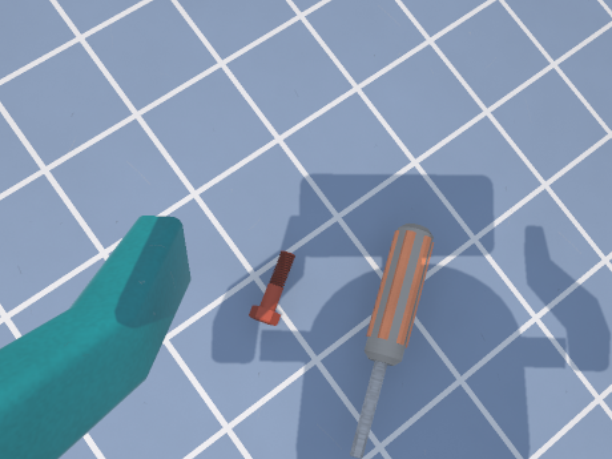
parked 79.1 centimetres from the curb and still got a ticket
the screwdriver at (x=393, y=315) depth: 31.8 centimetres
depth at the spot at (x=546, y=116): 36.4 centimetres
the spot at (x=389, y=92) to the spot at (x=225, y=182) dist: 10 centimetres
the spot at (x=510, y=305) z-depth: 34.1 centimetres
